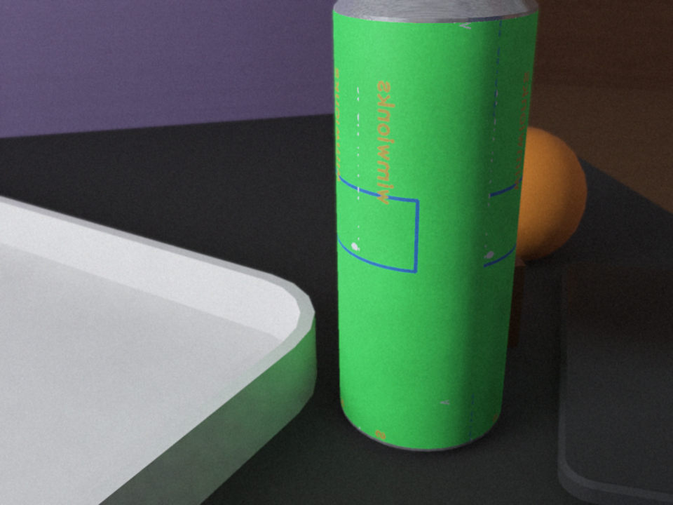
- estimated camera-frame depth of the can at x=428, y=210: 7.6 inches
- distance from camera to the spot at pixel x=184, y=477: 8.1 inches
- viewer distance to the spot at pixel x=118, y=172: 18.8 inches
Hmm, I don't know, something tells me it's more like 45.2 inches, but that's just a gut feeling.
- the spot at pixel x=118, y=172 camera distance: 18.8 inches
